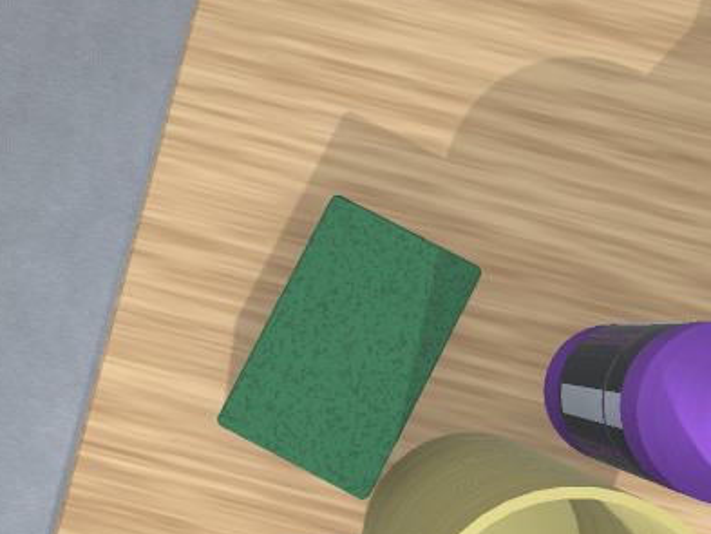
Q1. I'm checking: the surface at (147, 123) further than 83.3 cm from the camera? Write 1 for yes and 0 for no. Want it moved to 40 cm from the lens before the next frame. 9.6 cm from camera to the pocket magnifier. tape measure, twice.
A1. 1

